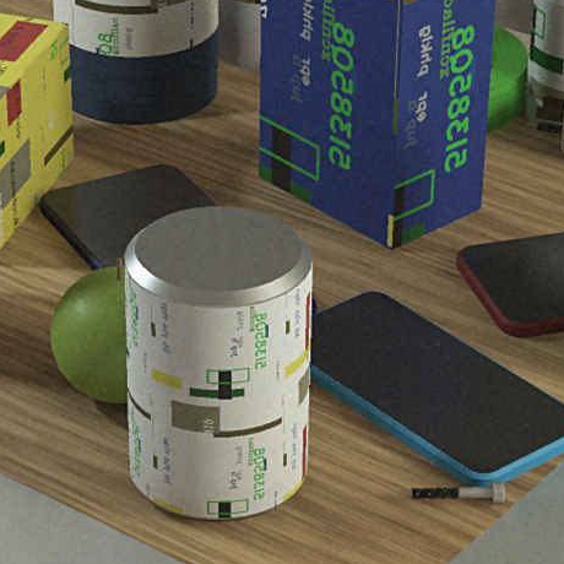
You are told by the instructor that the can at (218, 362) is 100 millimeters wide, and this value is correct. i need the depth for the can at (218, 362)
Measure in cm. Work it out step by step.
Physical size ≈ 10.0 cm (given)
Opposite edges: (128, 364), (309, 364)
Size in pixels = 309 - 128 = 181 px
Focal length ≈ 2360 px
Distance = focal length * physical size / size in pixels = 2360 * 10.0 / 181 = 130.4 cm
